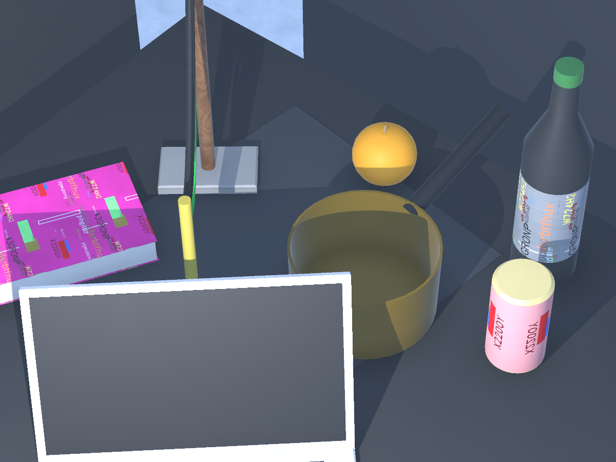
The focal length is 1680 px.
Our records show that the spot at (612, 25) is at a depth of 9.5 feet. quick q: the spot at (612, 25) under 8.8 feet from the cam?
No.
